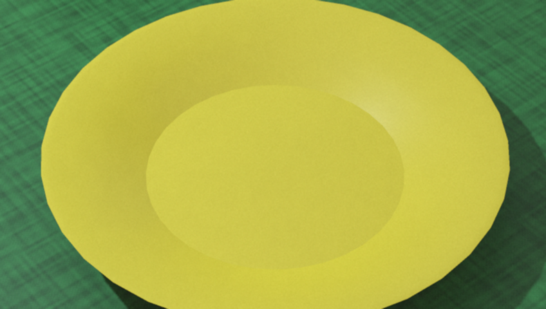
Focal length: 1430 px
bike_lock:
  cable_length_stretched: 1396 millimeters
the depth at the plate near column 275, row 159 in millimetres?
537 millimeters.

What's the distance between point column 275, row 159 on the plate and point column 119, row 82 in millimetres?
69 millimeters.

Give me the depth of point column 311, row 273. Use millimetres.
493 millimeters.

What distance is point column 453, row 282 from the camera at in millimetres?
499 millimeters.

